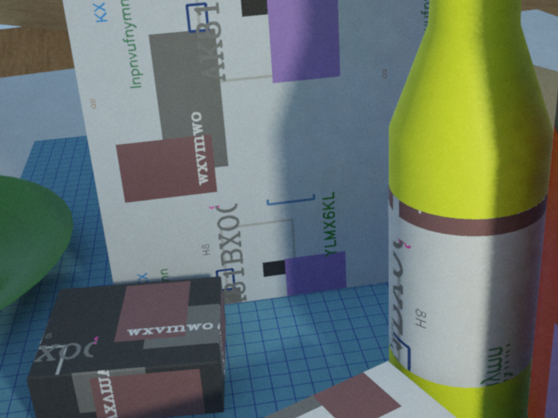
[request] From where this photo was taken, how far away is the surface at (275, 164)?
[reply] Roughly 41 cm.
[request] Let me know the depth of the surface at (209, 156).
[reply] 41 cm or so.
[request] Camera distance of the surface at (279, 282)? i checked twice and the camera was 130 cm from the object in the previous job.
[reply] Close to 45 cm.
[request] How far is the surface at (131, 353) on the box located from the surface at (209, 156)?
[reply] About 11 cm, straight-line.
